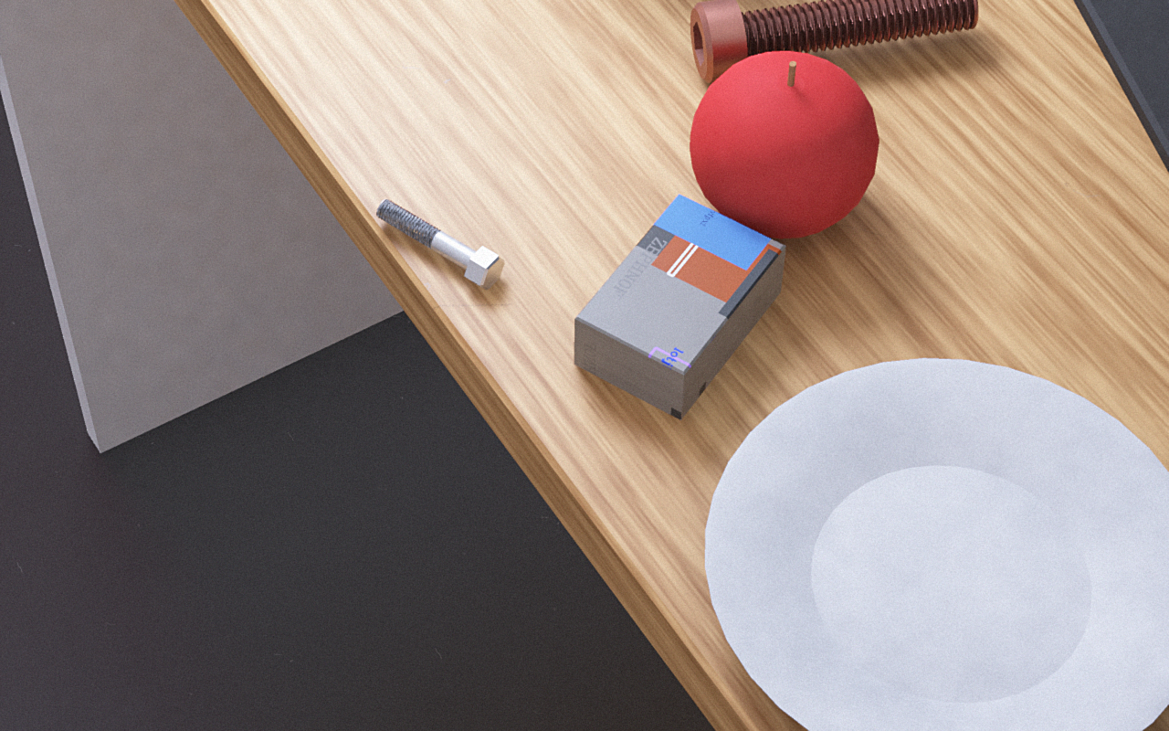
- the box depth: 85.3 centimetres
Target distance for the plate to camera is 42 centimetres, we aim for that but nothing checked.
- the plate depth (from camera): 82 centimetres
